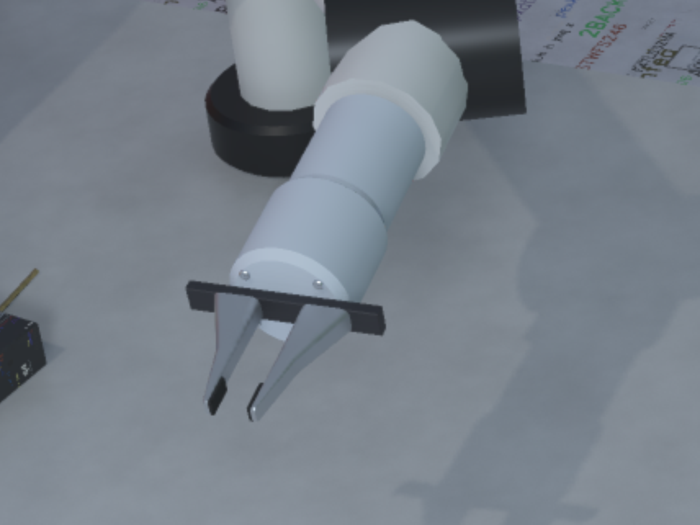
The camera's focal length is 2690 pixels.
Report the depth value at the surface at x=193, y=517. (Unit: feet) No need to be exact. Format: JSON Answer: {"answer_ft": 4}
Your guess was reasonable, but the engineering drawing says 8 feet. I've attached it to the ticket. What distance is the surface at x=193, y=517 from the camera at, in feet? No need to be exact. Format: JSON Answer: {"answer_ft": 8}
